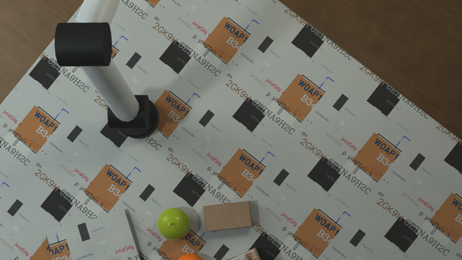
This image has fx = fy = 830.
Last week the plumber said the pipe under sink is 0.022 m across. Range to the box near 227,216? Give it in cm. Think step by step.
Actual size ~ 8.7 cm
Endpoints: (204, 218), (250, 213)
Size in pixels = sqrt((250 - 204)**2 + (218 - 213)**2) = 46 px
Distance = focal length * actual size / size in pixels = 830 * 8.7 / 46 = 157.0 cm
